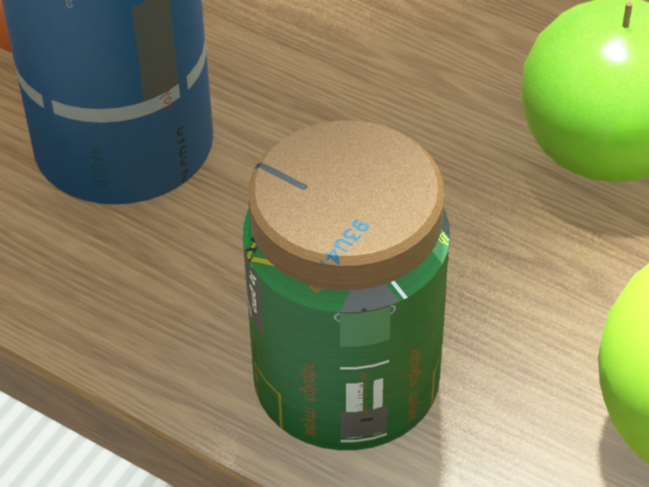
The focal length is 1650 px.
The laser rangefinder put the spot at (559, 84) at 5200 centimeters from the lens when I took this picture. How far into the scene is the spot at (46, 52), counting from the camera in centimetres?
Depth: 54.9 centimeters.
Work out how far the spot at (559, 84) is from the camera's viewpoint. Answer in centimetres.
I think there's been a mix-up: it looks like 57.7 centimeters, not 5200 centimeters.
